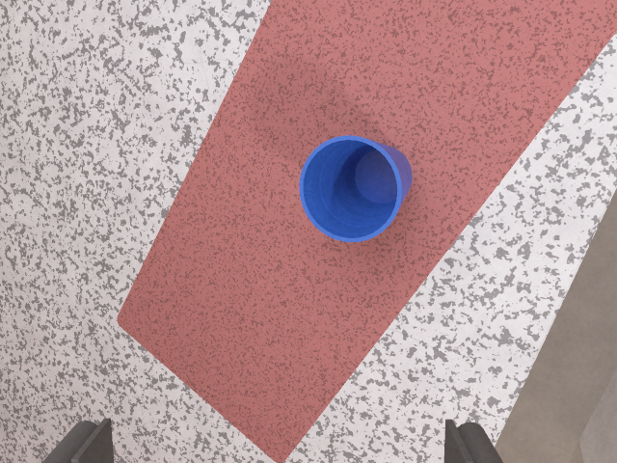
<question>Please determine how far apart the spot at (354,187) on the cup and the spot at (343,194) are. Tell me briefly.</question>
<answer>0.9 inches or so.</answer>
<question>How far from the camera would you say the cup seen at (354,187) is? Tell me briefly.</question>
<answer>Depth: 17.5 inches.</answer>
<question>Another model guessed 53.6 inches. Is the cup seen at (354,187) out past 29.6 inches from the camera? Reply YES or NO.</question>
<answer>NO</answer>
